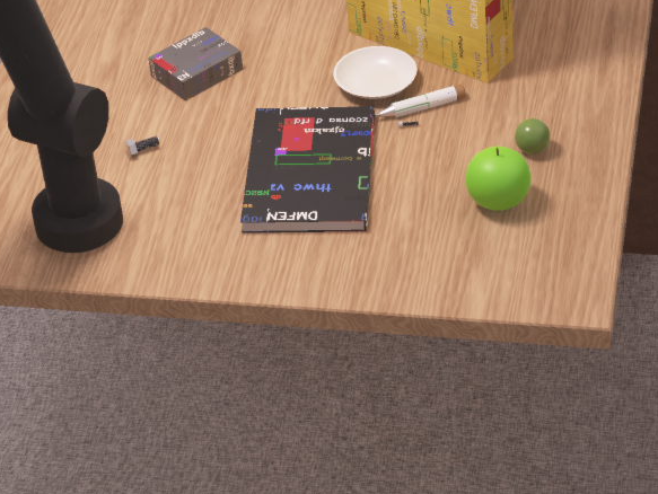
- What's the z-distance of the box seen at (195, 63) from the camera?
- 2.65 m.
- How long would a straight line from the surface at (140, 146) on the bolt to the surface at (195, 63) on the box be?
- 0.14 m.
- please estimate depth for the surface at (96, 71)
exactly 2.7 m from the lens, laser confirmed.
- 2.7 m.
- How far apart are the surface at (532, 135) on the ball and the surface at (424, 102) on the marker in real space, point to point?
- 0.15 m.
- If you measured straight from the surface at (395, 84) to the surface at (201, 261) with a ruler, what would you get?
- 0.36 m.
